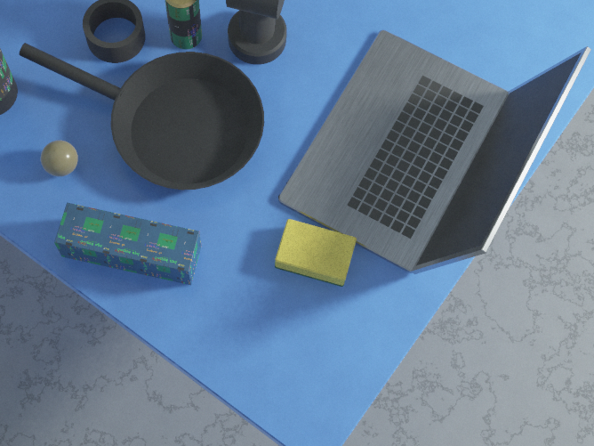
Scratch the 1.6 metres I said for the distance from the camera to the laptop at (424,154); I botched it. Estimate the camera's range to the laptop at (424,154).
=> 1.63 metres.
